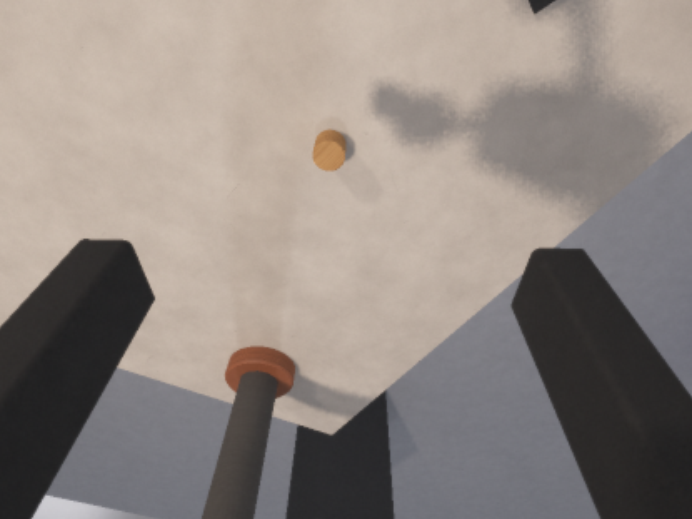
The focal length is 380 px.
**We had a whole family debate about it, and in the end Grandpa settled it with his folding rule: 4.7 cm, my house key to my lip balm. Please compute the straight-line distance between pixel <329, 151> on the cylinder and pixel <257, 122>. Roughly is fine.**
Approx. 7 cm.

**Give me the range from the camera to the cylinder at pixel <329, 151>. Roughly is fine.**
Approx. 30 cm.

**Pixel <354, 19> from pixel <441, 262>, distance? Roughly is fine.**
Approx. 25 cm.

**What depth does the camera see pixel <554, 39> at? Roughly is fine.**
Approx. 26 cm.

